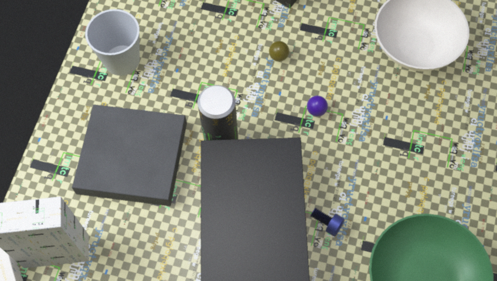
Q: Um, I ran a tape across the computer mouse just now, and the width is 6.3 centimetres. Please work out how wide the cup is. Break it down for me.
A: Distance from the camera ≈ 112.8 cm
Opposite edges: (87, 42), (139, 42)
Span in pixels = 139 - 87 = 52 px
Focal length ≈ 730 px
Physical span = distance from the camera × span in pixels / focal length = 112.8 × 52 / 730 = 8.0 cm
